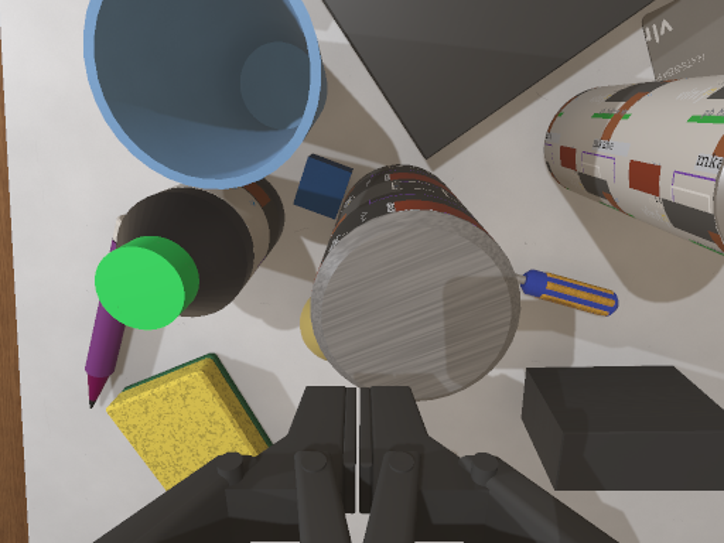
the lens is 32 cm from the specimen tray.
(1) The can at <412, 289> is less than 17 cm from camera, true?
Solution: Yes.
